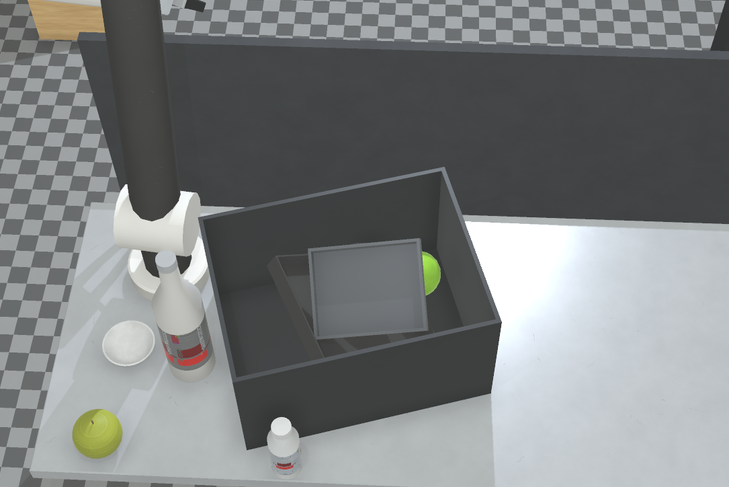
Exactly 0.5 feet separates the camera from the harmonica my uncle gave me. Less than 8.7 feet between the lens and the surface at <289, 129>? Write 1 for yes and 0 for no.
1
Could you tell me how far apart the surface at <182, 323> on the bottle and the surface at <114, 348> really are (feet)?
0.8 feet
